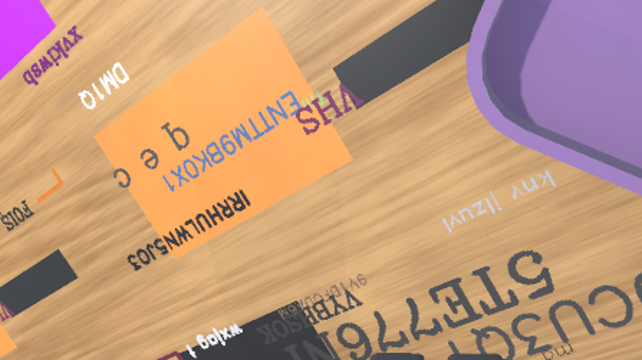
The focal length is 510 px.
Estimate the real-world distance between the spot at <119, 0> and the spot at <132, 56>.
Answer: ~27 millimetres
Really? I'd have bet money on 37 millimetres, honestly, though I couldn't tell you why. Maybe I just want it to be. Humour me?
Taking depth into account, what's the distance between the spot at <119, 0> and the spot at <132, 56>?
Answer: ~27 millimetres
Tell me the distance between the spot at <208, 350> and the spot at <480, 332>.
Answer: ~164 millimetres
